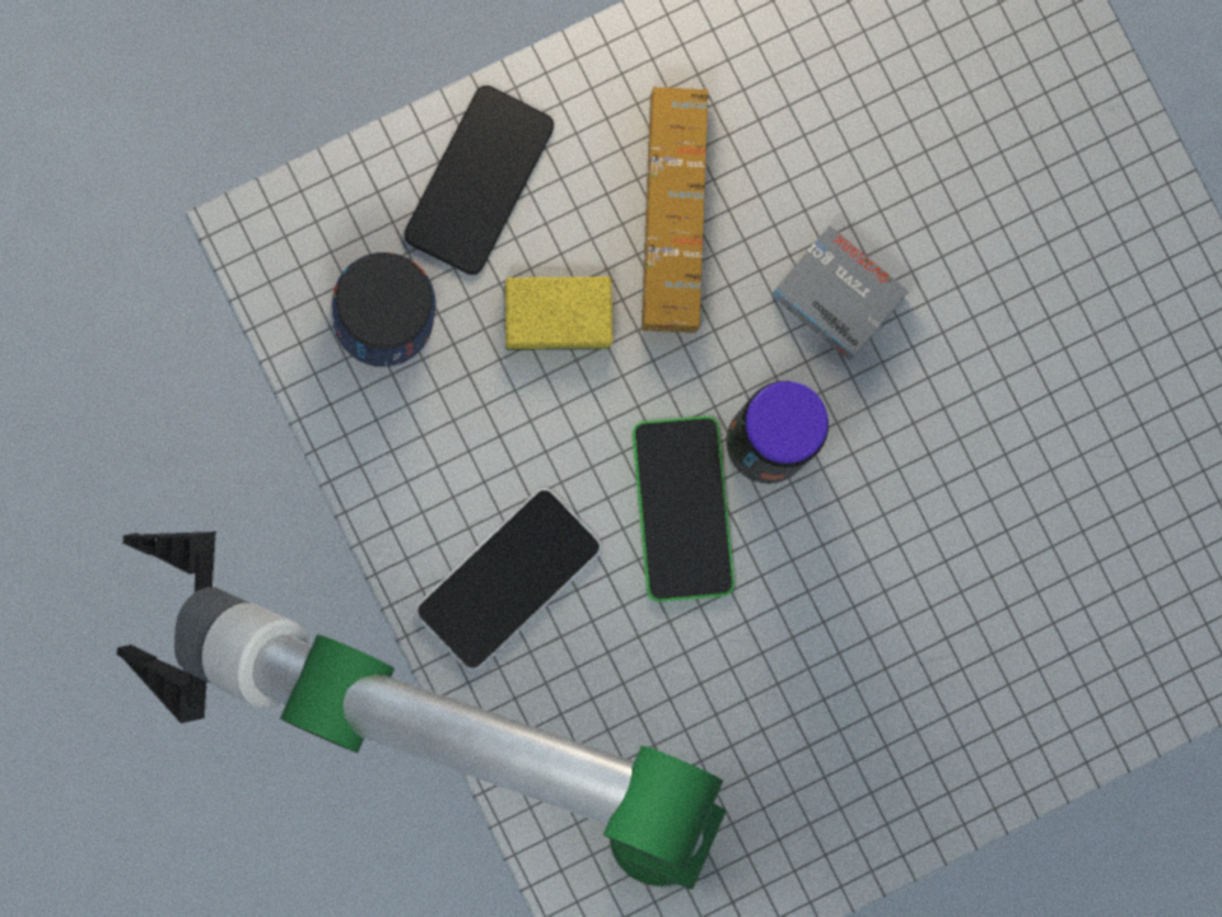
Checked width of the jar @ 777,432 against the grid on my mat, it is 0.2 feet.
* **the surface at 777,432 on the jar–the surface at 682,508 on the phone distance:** 0.5 feet.
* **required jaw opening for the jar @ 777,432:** 0.2 feet.
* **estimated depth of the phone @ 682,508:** 9.1 feet.
